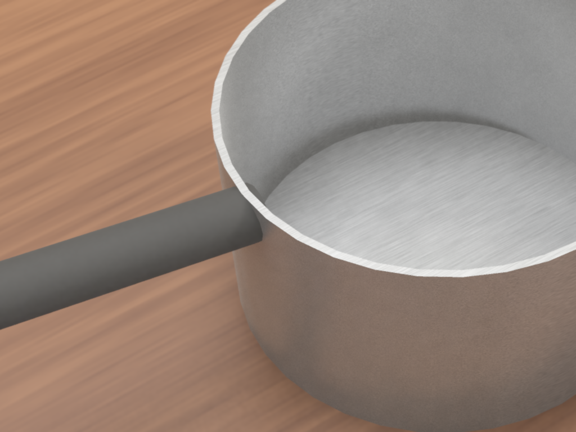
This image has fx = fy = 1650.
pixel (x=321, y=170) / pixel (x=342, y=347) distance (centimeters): 13
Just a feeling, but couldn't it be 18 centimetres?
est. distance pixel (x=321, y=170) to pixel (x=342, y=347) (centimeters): 13
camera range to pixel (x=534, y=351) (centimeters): 59
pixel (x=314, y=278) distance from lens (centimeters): 57
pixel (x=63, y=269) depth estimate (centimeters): 55
